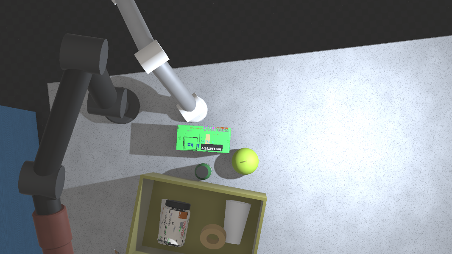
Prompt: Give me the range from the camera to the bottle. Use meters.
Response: 1.9 meters from the camera.

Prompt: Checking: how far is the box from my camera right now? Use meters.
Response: 1.91 meters from the camera.

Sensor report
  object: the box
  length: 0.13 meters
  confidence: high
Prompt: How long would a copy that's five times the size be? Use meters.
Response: Going by the figure you gave, it's 0.65 meters.

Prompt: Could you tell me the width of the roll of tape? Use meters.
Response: 0.06 meters wide.

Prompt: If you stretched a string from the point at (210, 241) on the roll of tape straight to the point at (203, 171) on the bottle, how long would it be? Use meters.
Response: It comes to 0.18 meters.

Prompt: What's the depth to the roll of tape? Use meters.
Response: Depth: 1.87 meters.

